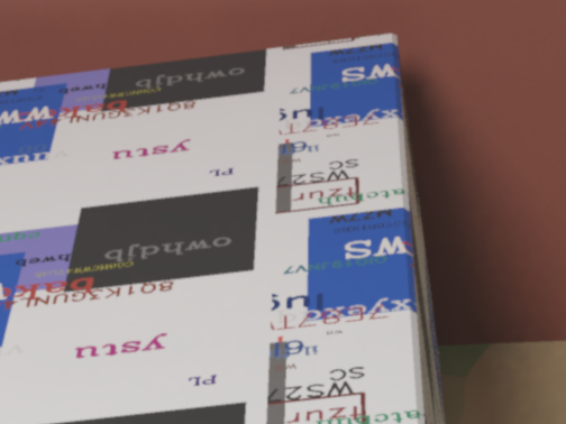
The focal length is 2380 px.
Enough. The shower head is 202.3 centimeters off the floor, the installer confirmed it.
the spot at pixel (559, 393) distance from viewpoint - 41.2 centimeters
